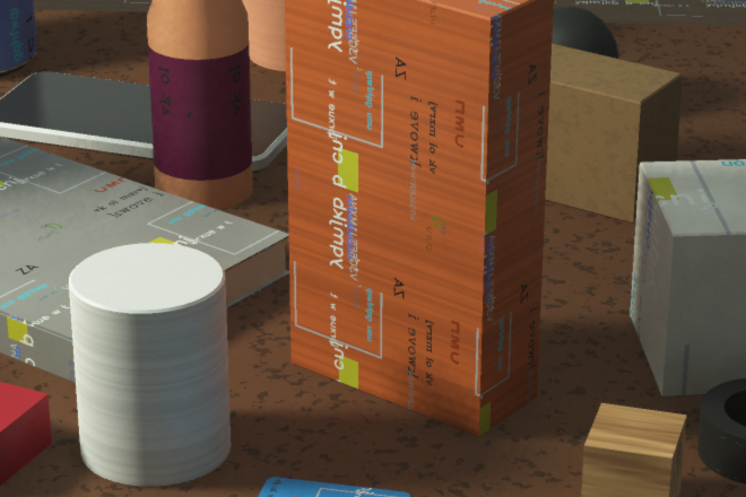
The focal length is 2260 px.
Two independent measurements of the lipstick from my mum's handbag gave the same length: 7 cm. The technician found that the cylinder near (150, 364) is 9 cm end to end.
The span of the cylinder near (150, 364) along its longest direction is 9 cm.
